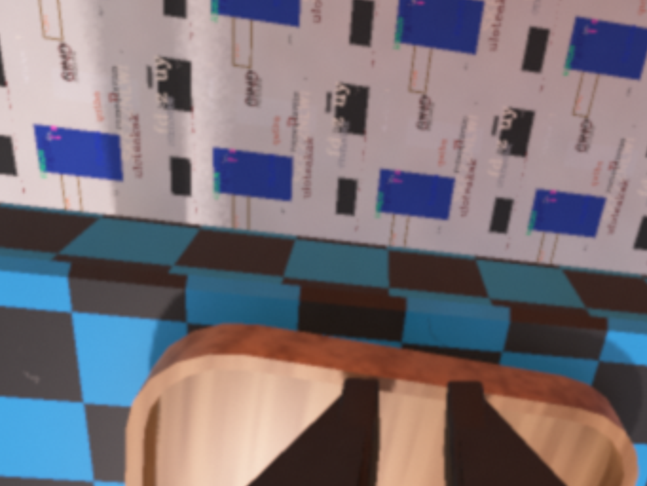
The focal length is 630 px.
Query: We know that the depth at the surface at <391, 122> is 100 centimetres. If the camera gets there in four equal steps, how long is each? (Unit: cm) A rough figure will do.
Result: It works out to 25 centimetres.
